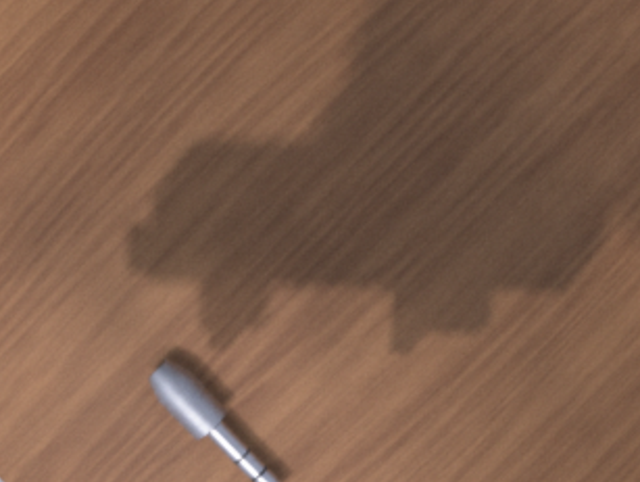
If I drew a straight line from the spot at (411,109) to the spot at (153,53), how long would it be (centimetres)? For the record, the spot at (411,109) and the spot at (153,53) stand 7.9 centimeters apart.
7.9 centimeters

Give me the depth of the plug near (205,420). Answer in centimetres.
about 19.6 centimeters

